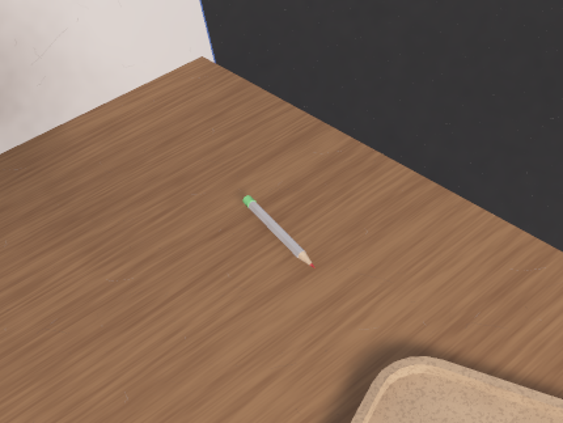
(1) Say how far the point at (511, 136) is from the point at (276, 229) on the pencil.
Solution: Roughly 1.37 meters in a straight line.
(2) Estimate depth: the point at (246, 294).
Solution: Roughly 0.45 meters.
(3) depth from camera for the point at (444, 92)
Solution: That's 1.9 meters.
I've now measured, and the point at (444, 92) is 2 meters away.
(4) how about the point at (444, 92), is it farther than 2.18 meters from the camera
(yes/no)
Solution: No
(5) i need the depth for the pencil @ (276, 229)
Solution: The camera is 0.5 meters from the pencil @ (276, 229).
